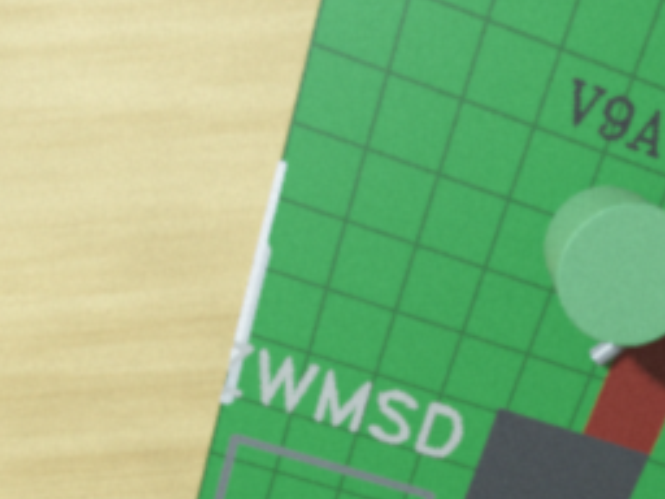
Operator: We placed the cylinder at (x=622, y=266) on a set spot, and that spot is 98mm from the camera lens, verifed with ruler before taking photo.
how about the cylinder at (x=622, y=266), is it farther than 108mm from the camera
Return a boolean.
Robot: false
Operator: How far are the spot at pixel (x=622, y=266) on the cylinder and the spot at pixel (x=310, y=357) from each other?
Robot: 57mm
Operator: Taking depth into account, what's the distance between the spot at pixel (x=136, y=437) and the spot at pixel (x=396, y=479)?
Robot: 46mm
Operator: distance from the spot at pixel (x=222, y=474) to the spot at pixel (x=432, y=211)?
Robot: 60mm
